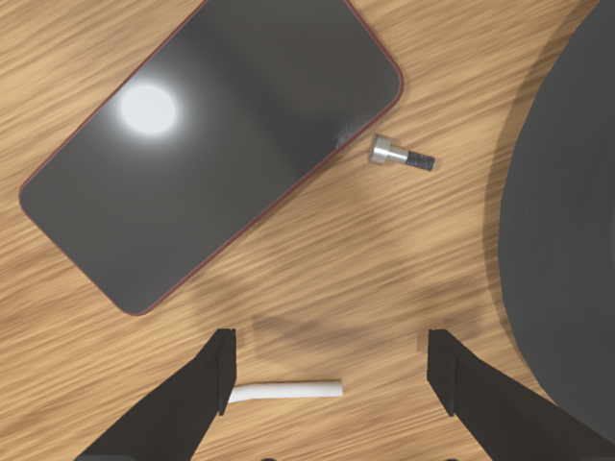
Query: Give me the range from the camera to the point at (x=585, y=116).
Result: Relative to the camera, the point at (x=585, y=116) sits at a depth of 5.6 in.
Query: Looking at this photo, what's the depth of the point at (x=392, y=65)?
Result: Seen from the camera, the point at (x=392, y=65) lies at a depth of 5.7 in.
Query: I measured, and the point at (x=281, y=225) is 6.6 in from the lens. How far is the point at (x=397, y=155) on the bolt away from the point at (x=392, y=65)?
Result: The distance from the point at (x=397, y=155) on the bolt to the point at (x=392, y=65) is 1.3 in.
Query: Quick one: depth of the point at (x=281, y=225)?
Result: The distance from the camera to the point at (x=281, y=225) is 6.6 in.
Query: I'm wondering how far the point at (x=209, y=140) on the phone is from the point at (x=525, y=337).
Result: The segment joining the point at (x=209, y=140) on the phone and the point at (x=525, y=337) has a length of 5.7 in.
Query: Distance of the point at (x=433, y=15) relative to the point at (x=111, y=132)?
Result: The distance from the point at (x=111, y=132) to the point at (x=433, y=15) is 5.1 in.
